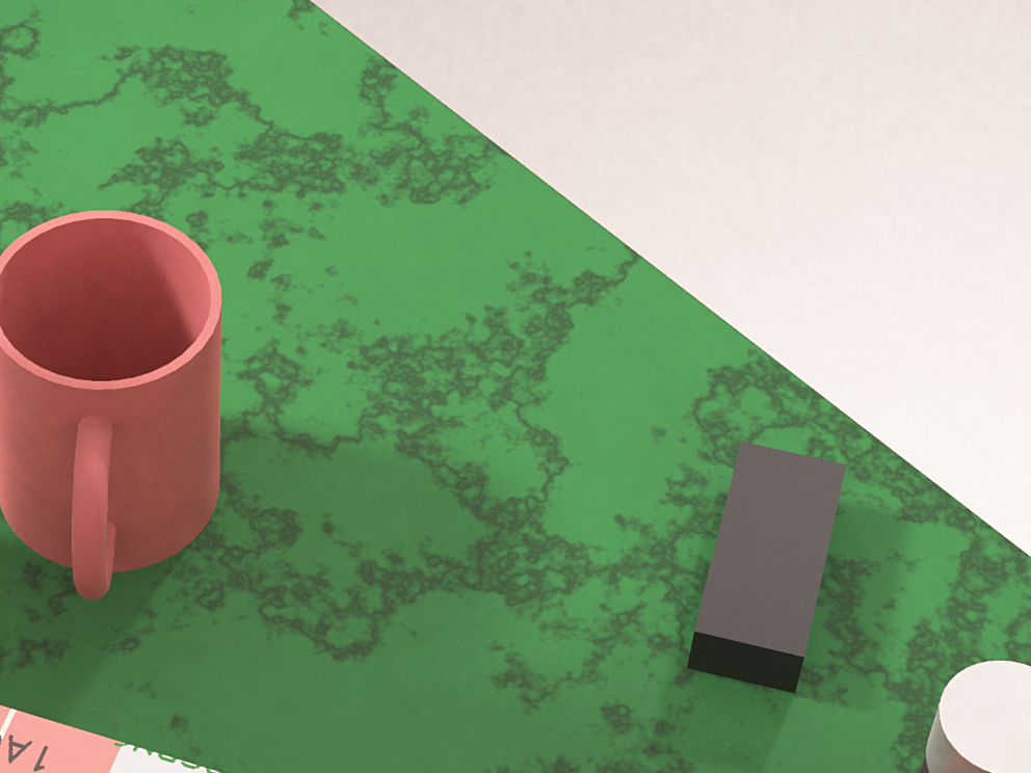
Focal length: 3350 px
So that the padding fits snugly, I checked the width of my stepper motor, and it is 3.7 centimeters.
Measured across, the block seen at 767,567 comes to 3.2 centimeters.
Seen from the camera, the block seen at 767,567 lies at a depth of 100.5 centimeters.
